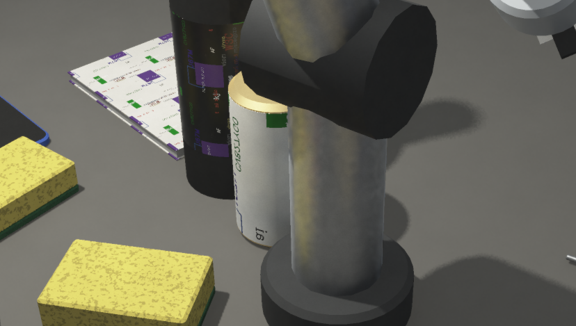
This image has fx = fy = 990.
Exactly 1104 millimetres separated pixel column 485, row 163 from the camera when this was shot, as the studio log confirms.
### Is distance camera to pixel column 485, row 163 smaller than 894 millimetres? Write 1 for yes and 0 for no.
0

